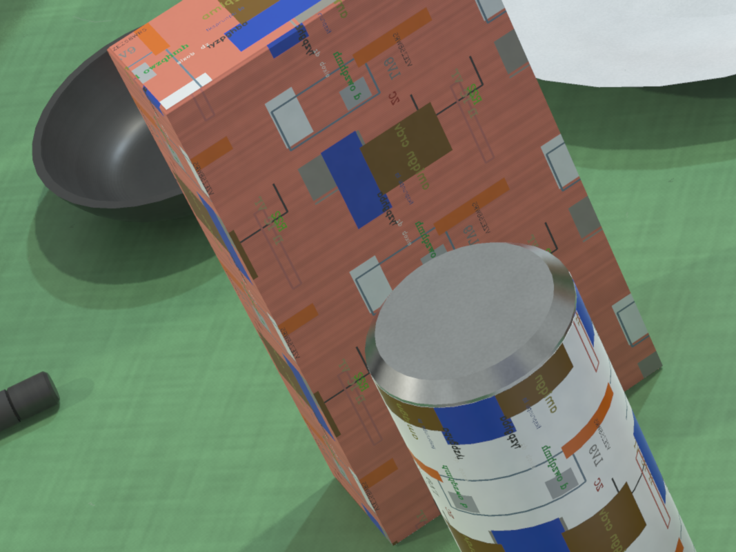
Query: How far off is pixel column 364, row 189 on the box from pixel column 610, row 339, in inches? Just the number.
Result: 4
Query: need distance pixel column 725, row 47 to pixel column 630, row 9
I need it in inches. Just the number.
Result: 2.1
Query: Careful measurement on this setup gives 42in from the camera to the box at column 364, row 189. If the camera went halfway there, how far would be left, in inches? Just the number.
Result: 21
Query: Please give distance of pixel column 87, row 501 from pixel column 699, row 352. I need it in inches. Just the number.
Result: 7.6
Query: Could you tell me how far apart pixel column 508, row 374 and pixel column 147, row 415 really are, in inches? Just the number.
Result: 10.8
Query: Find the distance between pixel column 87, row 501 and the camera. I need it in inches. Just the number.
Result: 47.1
